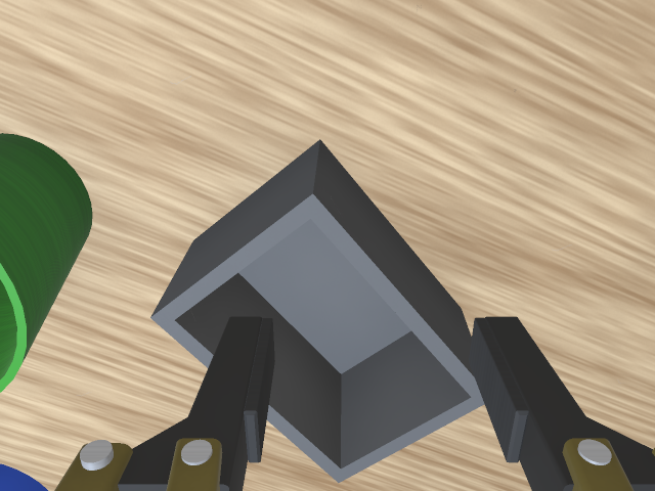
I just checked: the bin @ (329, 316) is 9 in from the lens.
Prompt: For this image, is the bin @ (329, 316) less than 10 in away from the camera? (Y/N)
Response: Y

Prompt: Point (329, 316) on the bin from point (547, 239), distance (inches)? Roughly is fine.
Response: 4 in

